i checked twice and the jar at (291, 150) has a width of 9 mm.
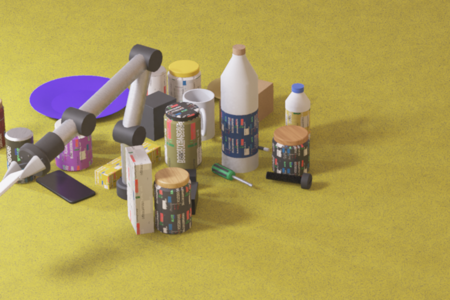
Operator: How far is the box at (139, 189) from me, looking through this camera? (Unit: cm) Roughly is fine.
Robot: 431 cm
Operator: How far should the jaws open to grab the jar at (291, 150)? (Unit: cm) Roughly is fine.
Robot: About 9 cm, going by the photo. Is 9 mm a typo?
